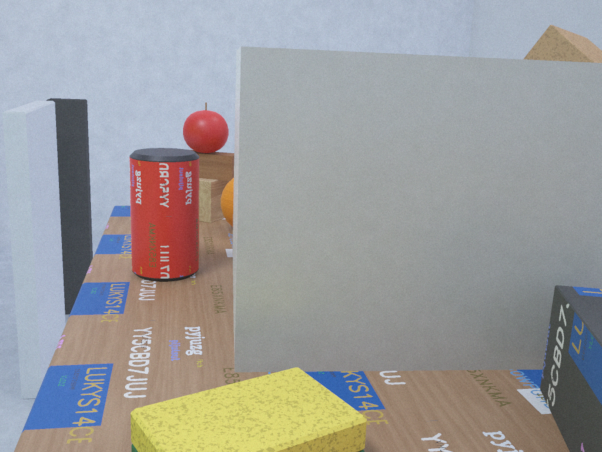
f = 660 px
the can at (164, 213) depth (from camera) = 61.4 cm
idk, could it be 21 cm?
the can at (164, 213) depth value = 61.4 cm
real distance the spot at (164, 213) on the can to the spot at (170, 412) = 29 cm
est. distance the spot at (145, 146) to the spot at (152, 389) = 291 cm
